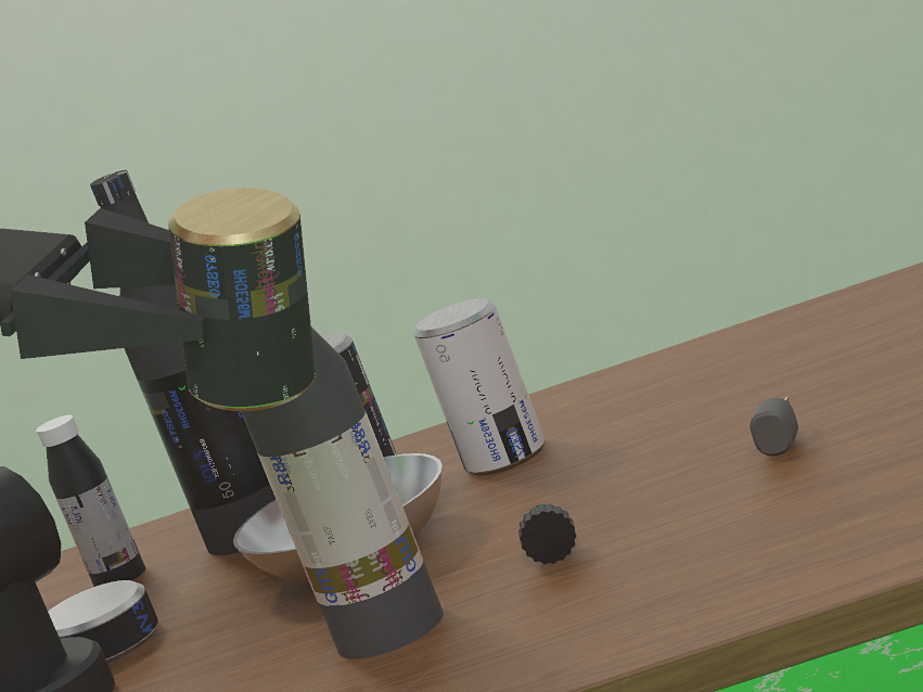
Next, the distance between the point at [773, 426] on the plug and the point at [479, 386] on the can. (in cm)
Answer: 27 centimetres.
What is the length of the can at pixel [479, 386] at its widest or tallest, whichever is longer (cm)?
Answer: 13 centimetres.
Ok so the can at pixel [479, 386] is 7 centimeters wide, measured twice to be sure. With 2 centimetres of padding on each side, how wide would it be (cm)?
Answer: 11 centimetres.
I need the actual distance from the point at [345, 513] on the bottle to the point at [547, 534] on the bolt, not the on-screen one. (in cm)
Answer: 16 centimetres.
